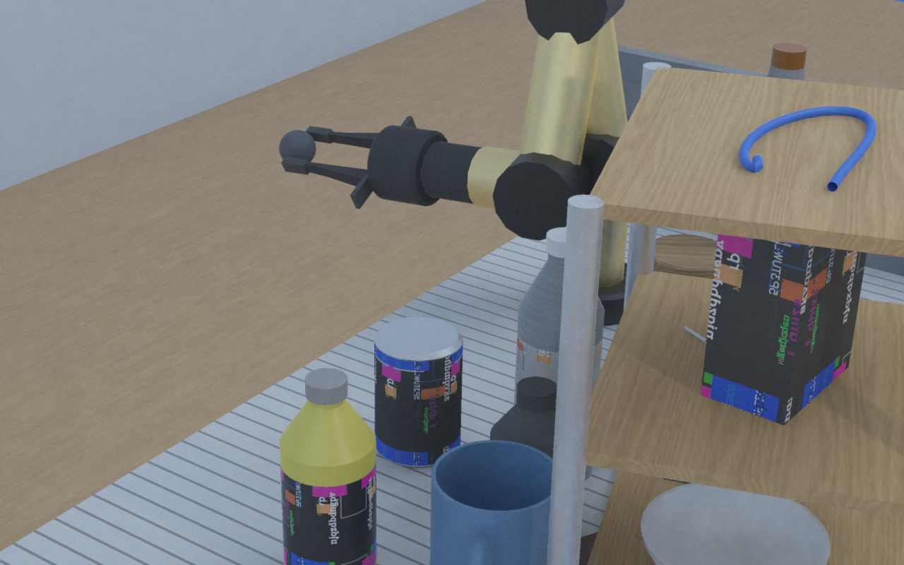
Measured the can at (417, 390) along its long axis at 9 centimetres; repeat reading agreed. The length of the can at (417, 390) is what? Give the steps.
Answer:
Real size = 9.0 cm (from the question)
So the length is 9.0 cm.
